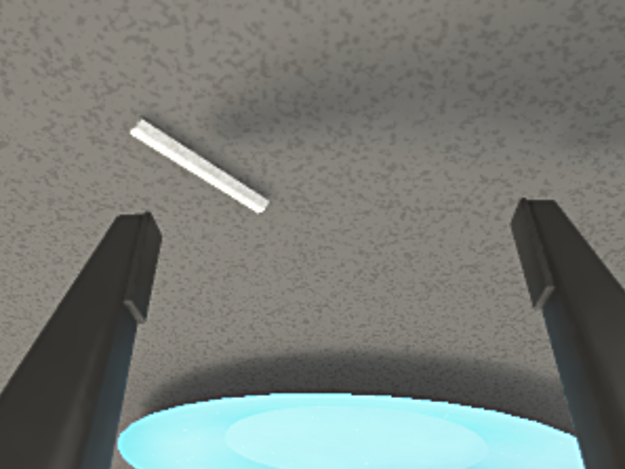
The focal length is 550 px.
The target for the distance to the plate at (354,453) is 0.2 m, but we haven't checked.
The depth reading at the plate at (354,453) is 0.36 m.
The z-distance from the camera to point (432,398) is 0.28 m.
